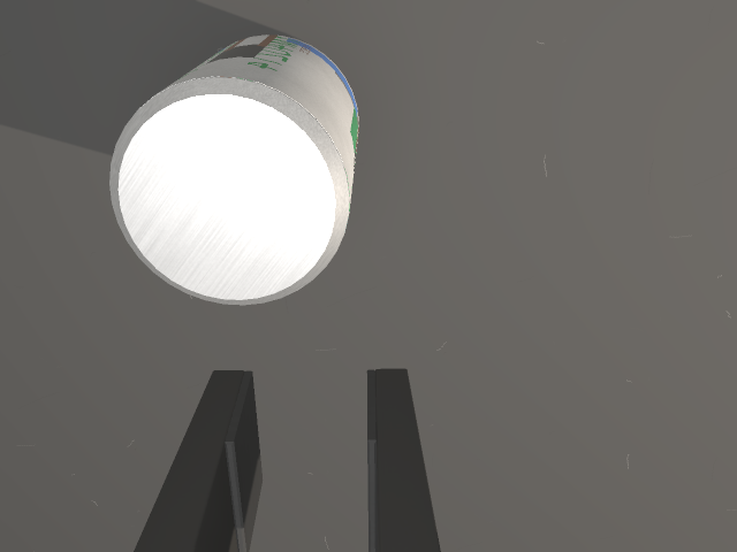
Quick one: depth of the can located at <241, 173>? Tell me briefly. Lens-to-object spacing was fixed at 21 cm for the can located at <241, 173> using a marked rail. According to the information above, 21 cm.
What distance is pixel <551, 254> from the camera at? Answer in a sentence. The camera is 34 cm from pixel <551, 254>.
